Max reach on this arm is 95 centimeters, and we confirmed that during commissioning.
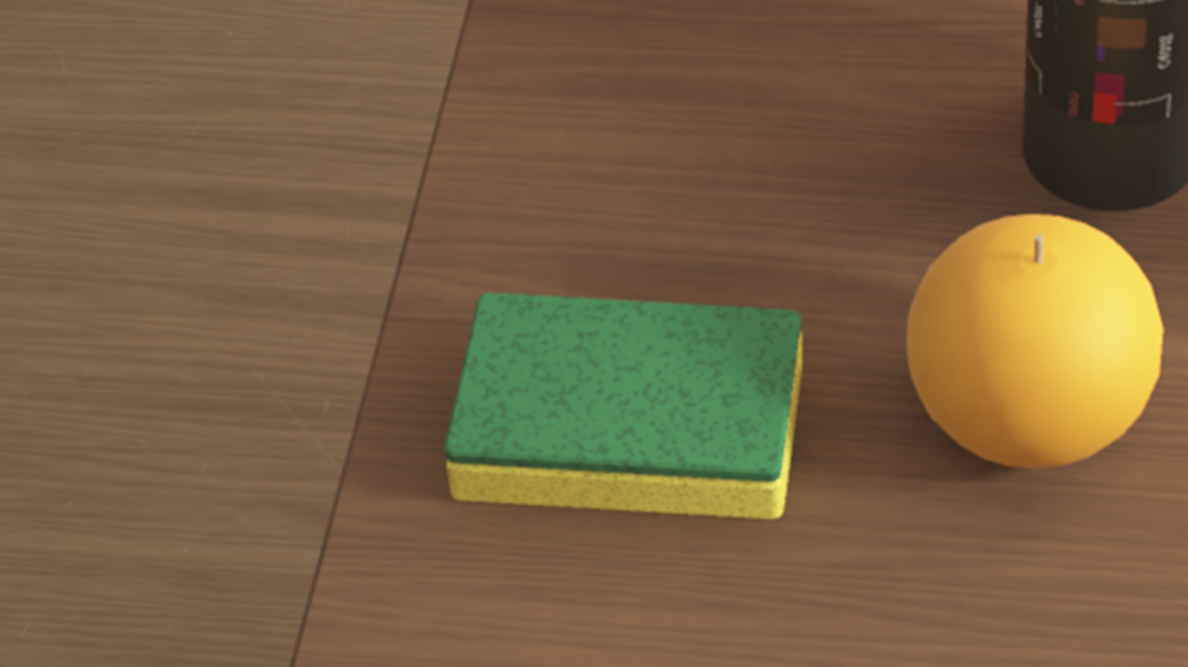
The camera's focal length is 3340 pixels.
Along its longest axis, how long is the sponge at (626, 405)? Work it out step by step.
Depth ≈ 101.1 cm
Endpoints: (456, 394), (794, 415)
Size in pixels = √((794 - 456)² + (415 - 394)²) = 339 px
Physical size = depth × size in pixels / focal length = 101.1 × 339 / 3340 = 10.3 cm
